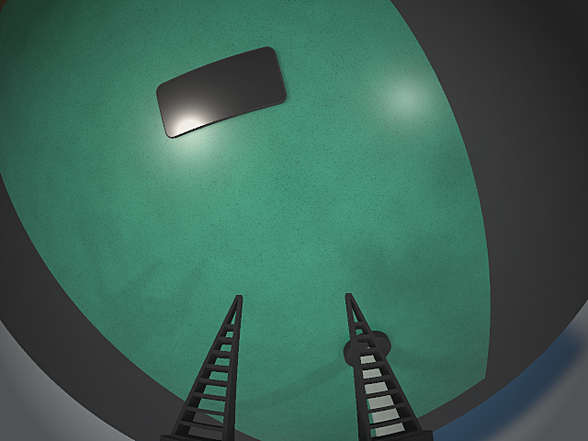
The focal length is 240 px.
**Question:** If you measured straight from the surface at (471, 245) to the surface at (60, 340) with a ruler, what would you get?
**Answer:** 112.7 inches

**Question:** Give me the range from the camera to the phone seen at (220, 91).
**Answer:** 9.4 inches

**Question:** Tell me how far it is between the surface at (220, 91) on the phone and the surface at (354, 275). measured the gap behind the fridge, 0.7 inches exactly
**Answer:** 11.8 inches

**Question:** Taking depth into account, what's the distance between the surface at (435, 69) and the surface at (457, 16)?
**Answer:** 15.2 inches

